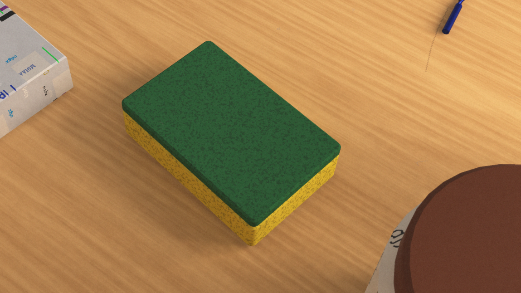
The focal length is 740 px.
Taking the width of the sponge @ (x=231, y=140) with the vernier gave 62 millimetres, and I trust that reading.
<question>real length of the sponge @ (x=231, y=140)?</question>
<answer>92 millimetres</answer>
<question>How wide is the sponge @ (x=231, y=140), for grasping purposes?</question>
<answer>62 millimetres</answer>
